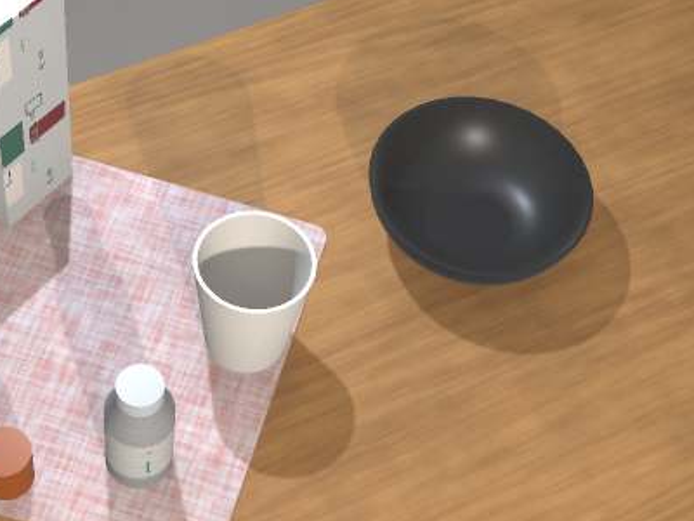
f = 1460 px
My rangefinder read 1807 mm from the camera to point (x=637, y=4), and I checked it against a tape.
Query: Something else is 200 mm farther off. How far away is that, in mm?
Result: It works out to 2007 mm.
